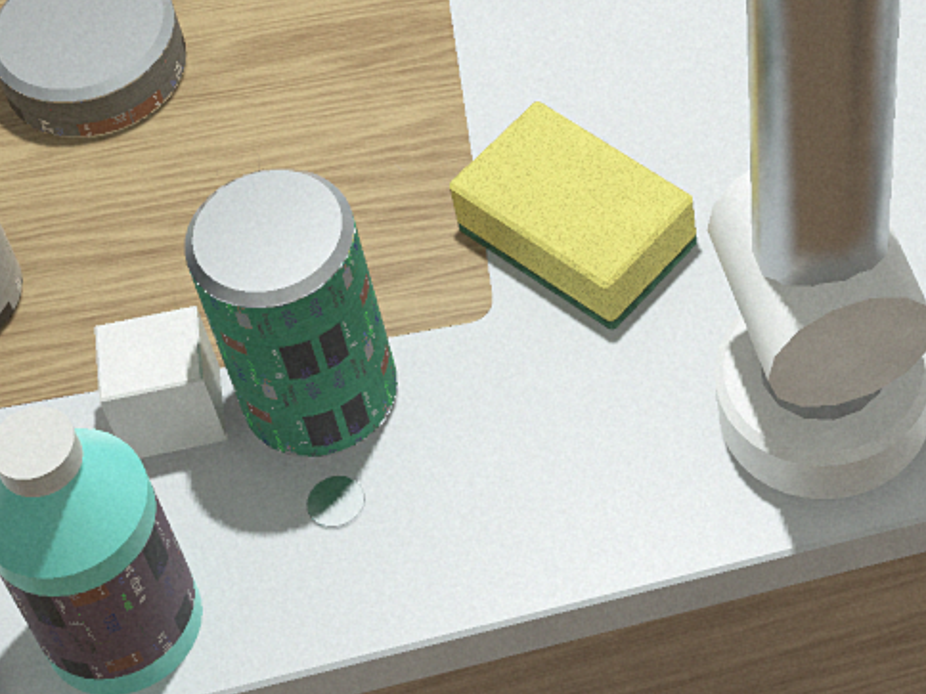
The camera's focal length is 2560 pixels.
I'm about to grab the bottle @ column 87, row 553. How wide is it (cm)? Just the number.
6.1
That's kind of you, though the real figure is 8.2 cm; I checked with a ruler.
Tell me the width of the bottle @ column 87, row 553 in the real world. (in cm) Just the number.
8.2
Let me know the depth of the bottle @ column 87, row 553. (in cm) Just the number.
125.8
